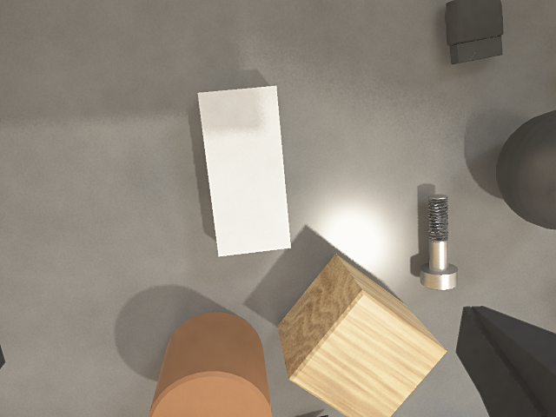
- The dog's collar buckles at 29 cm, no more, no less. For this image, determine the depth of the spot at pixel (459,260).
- Approx. 24.4 cm.
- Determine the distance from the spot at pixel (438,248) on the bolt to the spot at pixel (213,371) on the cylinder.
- Approx. 12.6 cm.
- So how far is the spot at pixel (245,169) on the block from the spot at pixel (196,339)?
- Approx. 8.3 cm.
